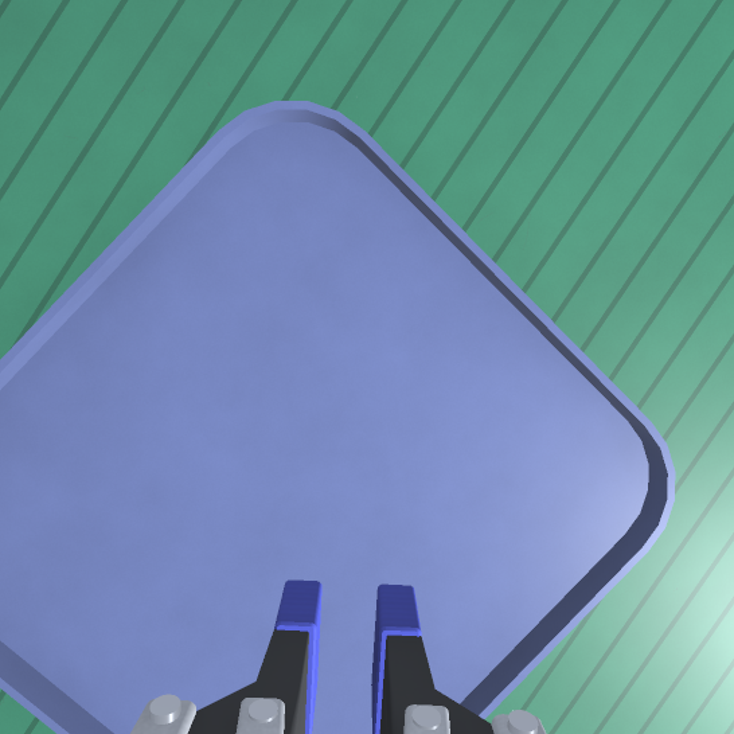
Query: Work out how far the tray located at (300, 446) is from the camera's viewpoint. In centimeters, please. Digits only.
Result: 26.7
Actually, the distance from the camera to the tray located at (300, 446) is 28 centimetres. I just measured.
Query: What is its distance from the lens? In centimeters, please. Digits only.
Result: 28
